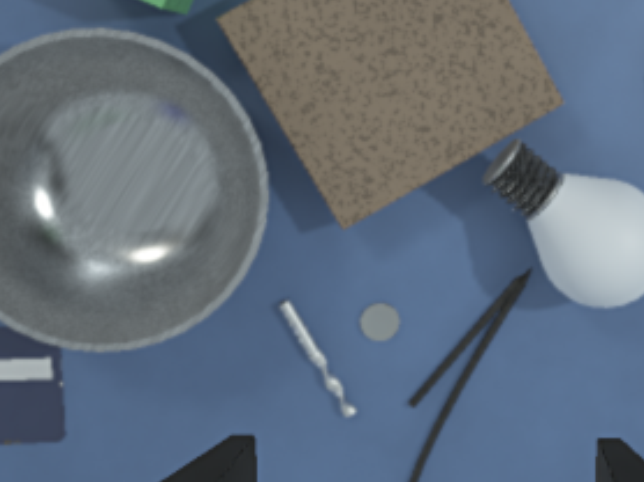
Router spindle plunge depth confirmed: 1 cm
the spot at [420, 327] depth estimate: 40.6 cm.
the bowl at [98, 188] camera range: 39.9 cm.
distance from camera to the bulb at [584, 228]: 34.1 cm.
